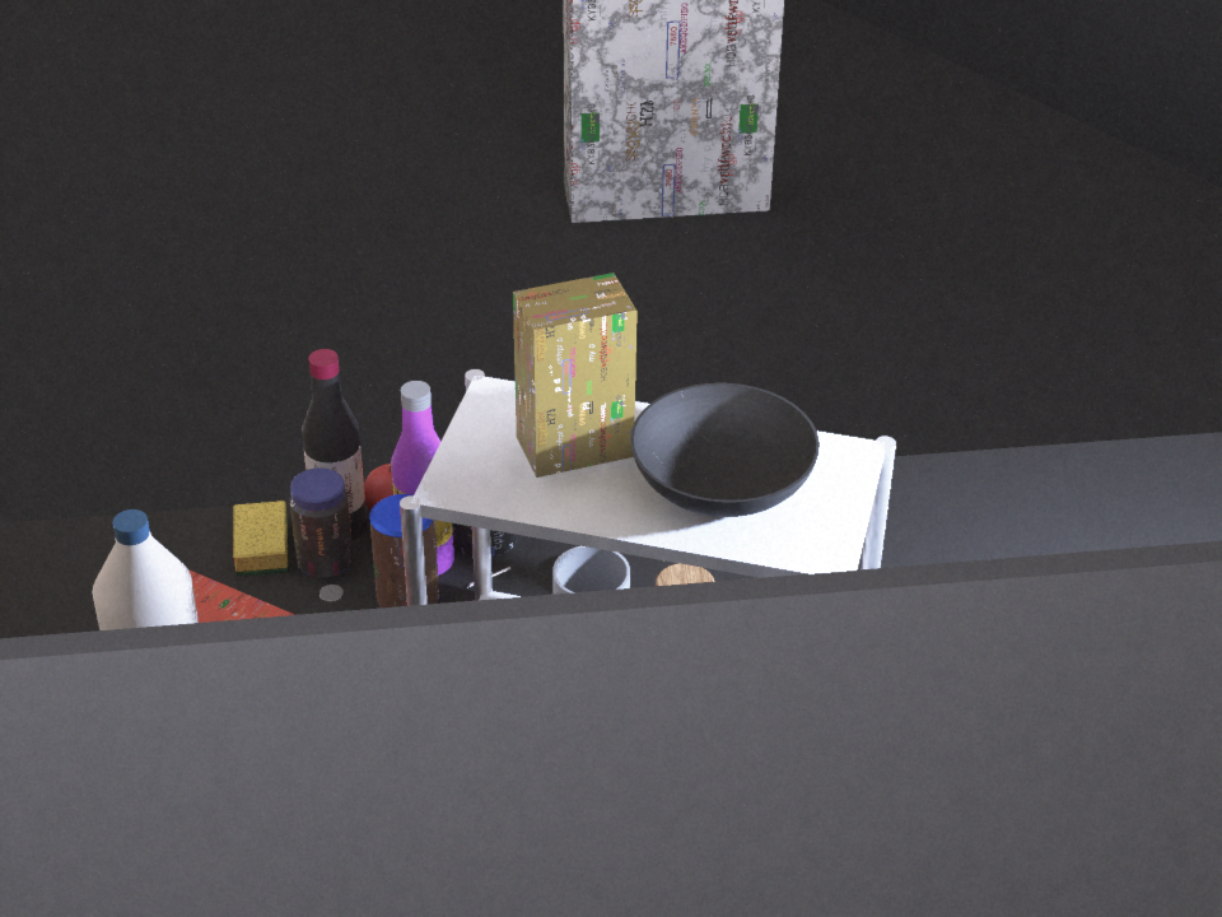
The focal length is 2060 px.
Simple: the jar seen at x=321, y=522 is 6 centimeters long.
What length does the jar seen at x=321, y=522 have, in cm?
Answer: 6 centimeters.
